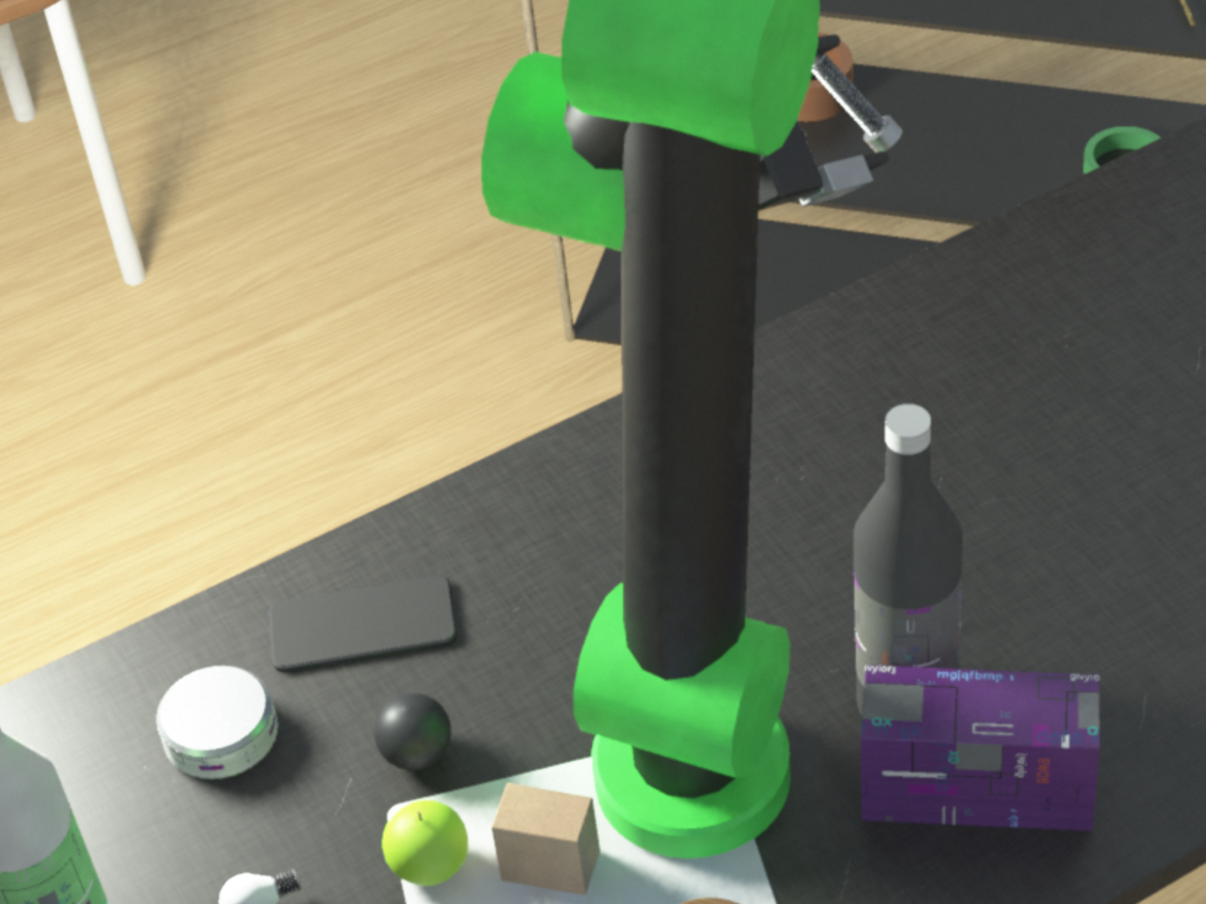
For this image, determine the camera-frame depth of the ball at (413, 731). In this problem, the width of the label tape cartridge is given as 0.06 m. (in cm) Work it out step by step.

True size: about 5.5 cm
Edge pixels: (378, 714), (446, 748)
Apparent size = sqrt((446 - 378)^2 + (748 - 714)^2) = 76 px
Focal length: about 2660 px
Distance = focal length * true size / apparent size = 2660 * 5.5 / 76 = 192.5 cm
